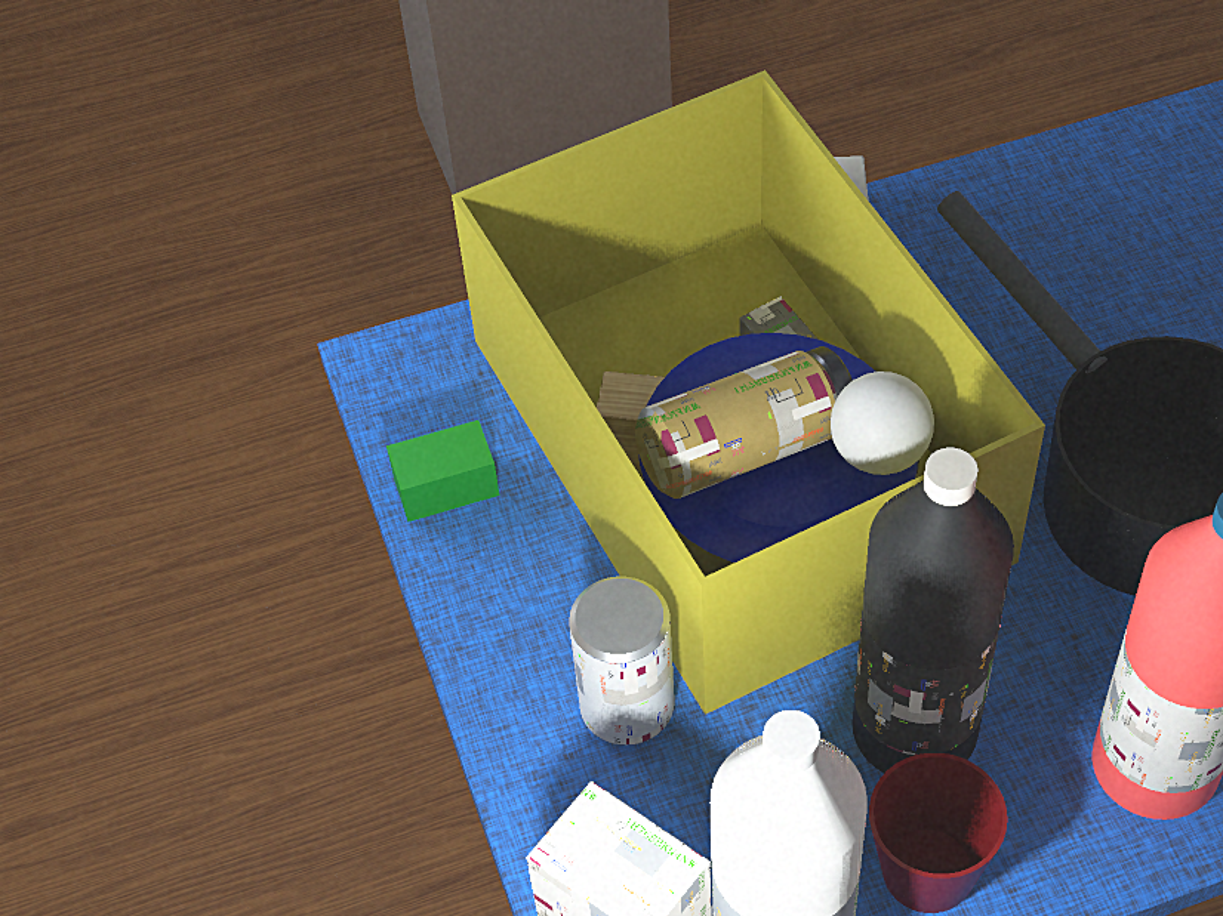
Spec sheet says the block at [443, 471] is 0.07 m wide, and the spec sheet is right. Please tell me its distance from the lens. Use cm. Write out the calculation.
Actual size ≈ 7.0 cm (as stated)
Endpoints: (395, 484), (490, 457)
Size in pixels = √((490 - 395)² + (484 - 457)²) = 99 px
Focal length ≈ 2150 px
Depth = focal length × actual size / size in pixels = 2150 × 7.0 / 99 = 152.0 cm
